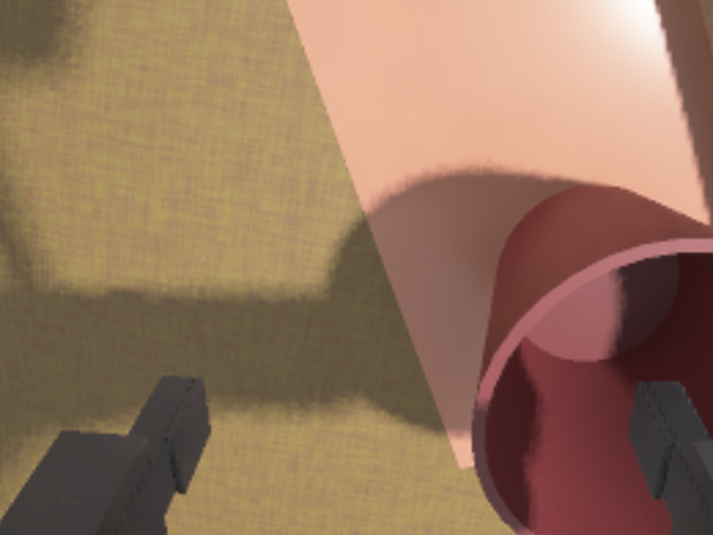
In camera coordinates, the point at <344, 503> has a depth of 11 in.
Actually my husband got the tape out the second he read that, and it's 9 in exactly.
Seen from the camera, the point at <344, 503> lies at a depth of 9 in.
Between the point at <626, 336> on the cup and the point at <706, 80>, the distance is 3 in.
